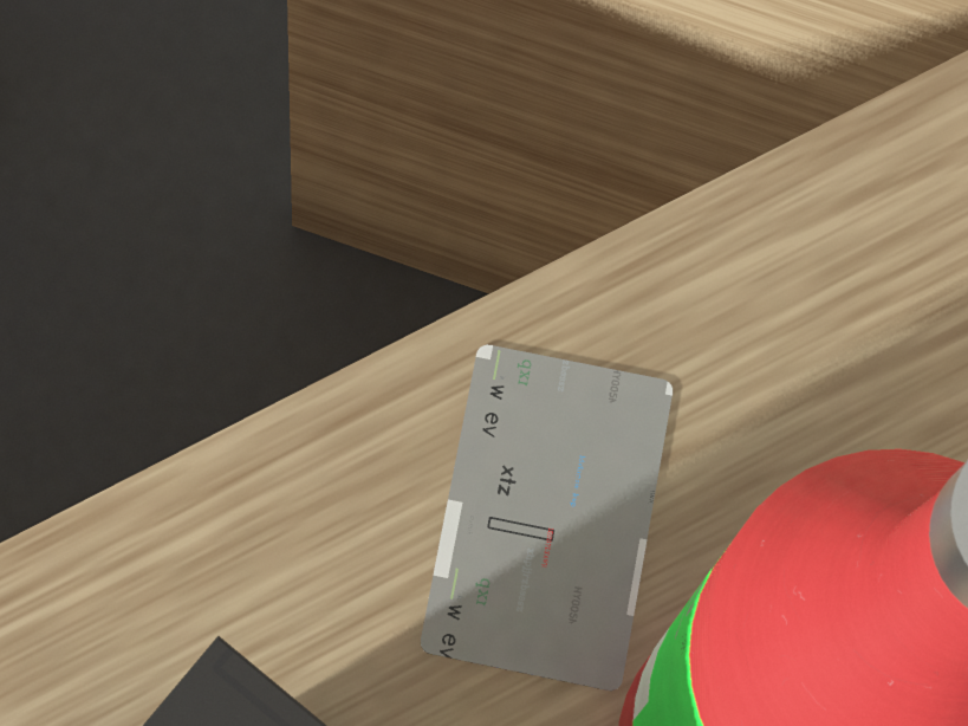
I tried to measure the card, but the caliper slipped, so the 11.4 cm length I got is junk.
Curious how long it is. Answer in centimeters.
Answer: About 8.6 cm.
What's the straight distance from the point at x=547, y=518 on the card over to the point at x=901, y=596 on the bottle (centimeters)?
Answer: It's about 26.7 cm.
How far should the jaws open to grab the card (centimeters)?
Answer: It's about 5.4 cm across.
